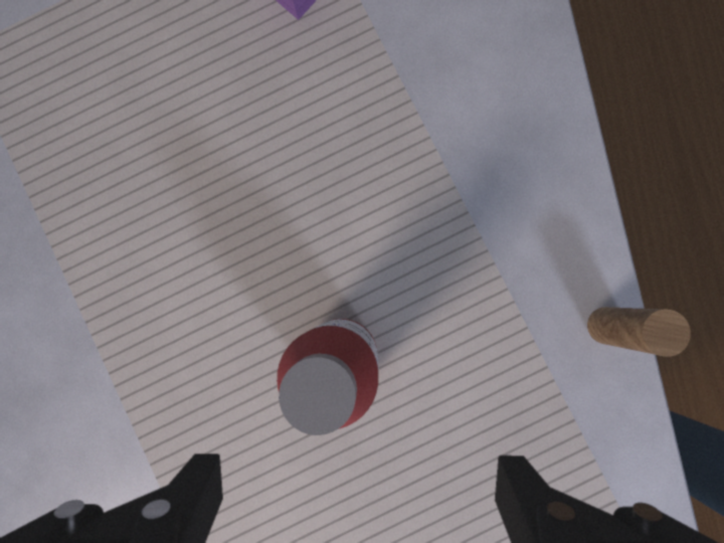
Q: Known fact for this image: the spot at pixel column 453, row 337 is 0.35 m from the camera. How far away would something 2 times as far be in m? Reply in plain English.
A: Going by the figure you gave, it's 0.7 m.
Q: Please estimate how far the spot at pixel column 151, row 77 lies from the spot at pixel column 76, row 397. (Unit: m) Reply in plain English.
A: It comes to 0.24 m.
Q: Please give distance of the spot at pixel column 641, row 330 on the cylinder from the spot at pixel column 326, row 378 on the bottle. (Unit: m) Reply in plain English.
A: It comes to 0.19 m.
